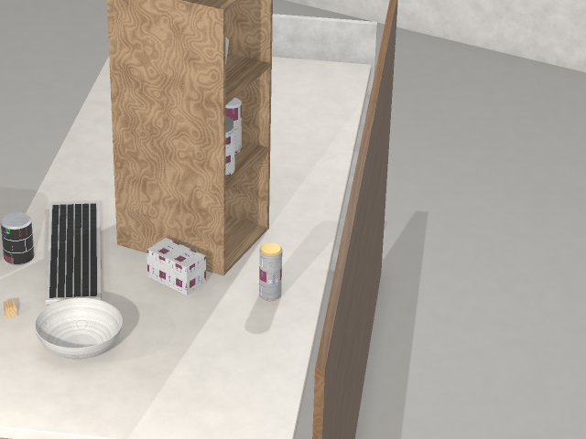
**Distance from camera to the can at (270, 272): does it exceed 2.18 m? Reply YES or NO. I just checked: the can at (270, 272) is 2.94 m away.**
YES.

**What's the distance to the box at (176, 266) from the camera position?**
About 2.97 m.

